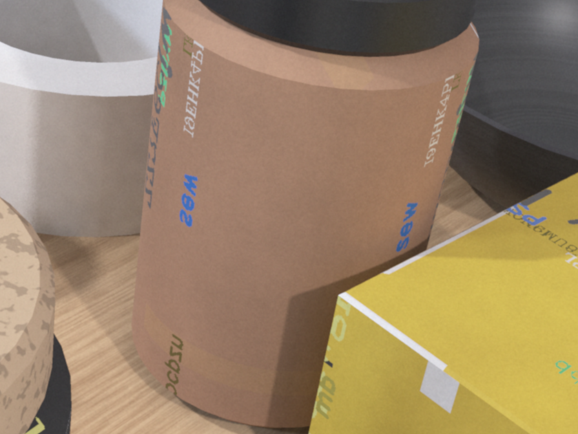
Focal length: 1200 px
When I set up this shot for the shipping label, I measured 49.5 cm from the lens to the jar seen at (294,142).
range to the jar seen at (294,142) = 49.5 cm.
